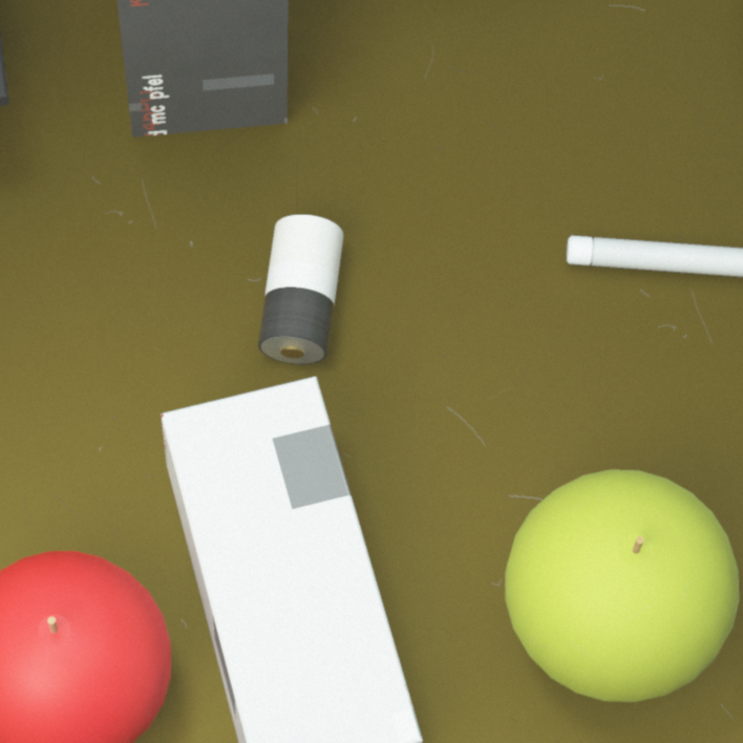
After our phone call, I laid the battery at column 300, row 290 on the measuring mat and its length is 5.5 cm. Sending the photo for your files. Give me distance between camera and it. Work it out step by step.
Real size ≈ 5.5 cm (given)
Opposite edges: (290, 363), (311, 217)
Apparent size = √((311 − 290)² + (363 − 217)²) = 148 px
Focal length ≈ 2400 px
Depth = focal length × real size ÷ apparent size = 2400 × 5.5 ÷ 148 = 89.2 cm
